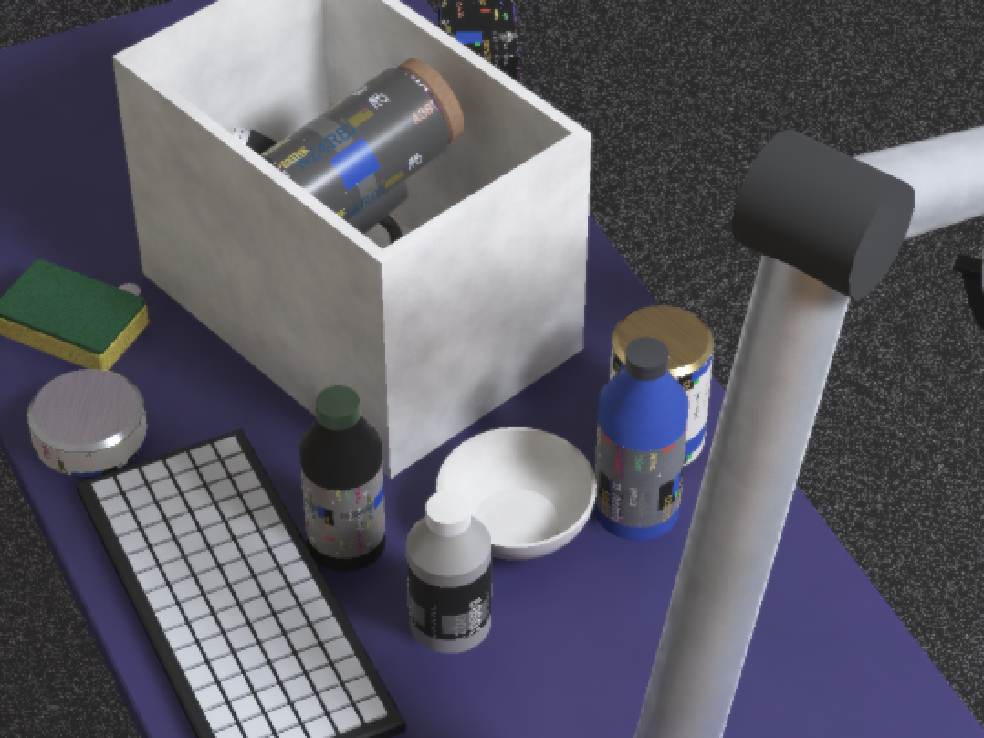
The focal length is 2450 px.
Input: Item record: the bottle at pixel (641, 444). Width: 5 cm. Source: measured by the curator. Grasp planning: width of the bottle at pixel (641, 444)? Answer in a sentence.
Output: The physical width of the bottle at pixel (641, 444) comes out to 5 cm.
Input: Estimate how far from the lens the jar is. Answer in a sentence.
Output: The distance between the lens and the jar is 140 cm.
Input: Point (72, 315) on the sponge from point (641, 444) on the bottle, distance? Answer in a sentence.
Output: Measured in 3D, the distance from point (72, 315) on the sponge to point (641, 444) on the bottle is 38 cm.
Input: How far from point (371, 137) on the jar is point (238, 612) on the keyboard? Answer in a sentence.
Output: Point (238, 612) on the keyboard and point (371, 137) on the jar are 28 cm apart.
